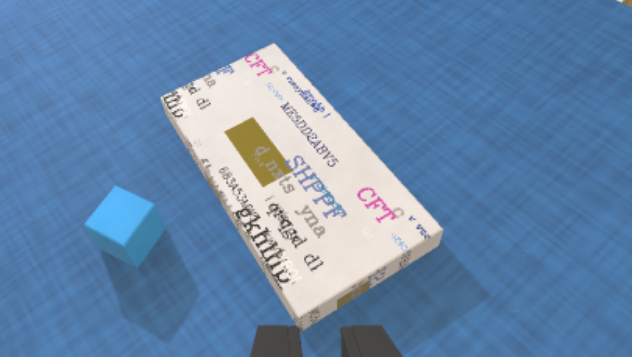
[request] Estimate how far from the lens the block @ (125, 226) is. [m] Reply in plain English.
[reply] I'd estimate 0.338 meters.
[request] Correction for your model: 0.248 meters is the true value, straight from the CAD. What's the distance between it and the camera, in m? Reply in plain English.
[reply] The answer is 0.248 meters.
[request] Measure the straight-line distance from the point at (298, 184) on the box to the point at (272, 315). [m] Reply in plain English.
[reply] Straight line: 0.058 meters.
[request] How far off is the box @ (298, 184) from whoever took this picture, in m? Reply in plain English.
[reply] Depth: 0.267 meters.
